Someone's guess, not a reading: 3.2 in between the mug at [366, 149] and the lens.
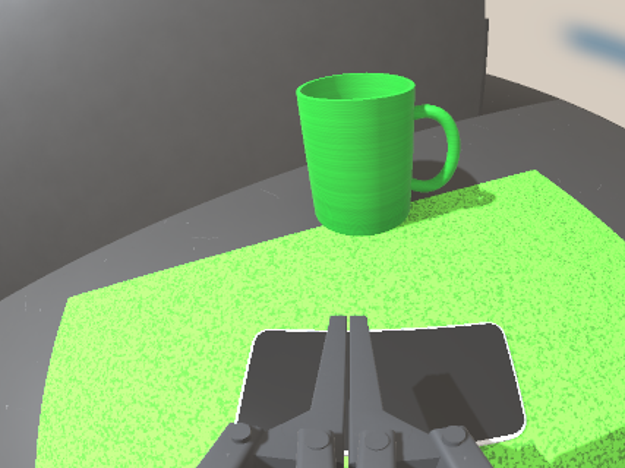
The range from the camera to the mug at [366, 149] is 7.6 in.
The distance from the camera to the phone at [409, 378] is 5.6 in.
